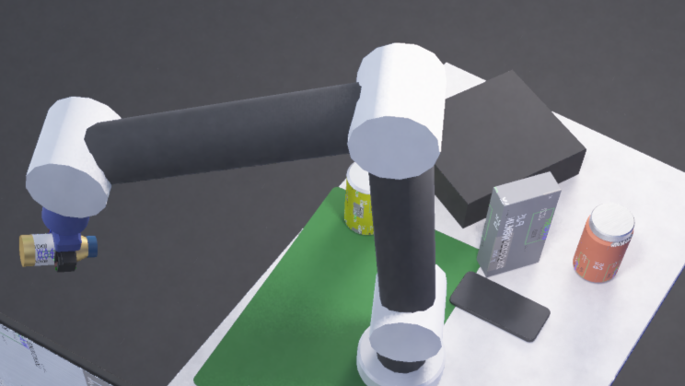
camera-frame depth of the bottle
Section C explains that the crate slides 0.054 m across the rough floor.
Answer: 1.49 m.
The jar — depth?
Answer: 1.64 m.
